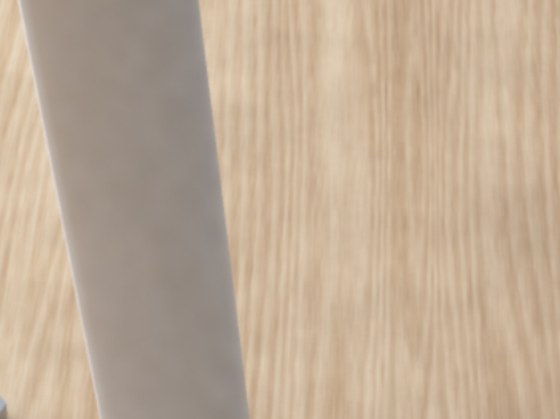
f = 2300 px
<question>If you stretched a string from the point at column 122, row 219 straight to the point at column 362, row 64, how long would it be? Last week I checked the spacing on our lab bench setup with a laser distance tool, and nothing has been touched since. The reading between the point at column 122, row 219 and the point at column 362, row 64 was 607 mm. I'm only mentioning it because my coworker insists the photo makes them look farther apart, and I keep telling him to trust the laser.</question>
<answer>607 mm.</answer>
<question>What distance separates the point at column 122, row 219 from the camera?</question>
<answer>~774 mm.</answer>
